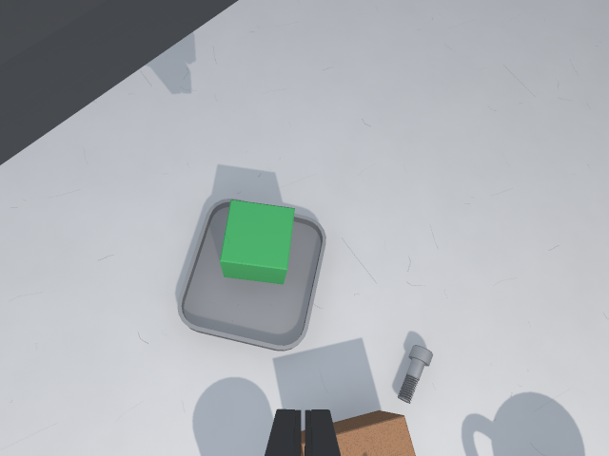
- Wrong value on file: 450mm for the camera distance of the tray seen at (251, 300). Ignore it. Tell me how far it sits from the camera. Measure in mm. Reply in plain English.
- Roughly 379mm from the viewpoint.
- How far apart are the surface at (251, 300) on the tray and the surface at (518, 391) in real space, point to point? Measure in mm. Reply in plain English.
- Looks like 252mm.
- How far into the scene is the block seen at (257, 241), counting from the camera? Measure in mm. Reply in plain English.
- Around 342mm.
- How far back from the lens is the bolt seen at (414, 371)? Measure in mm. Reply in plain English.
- The bolt seen at (414, 371) sits about 361mm away.
